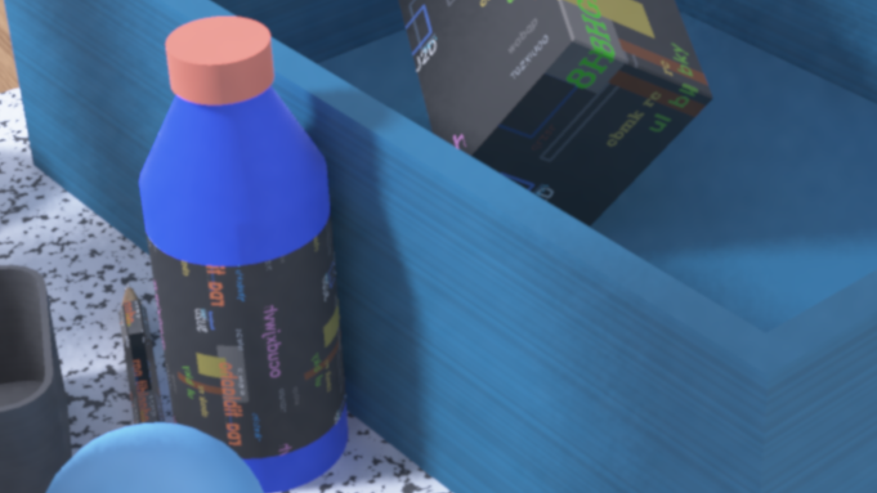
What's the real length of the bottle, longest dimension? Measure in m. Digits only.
0.154

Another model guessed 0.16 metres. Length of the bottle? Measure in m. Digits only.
0.154

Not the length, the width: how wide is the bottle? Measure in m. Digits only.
0.054

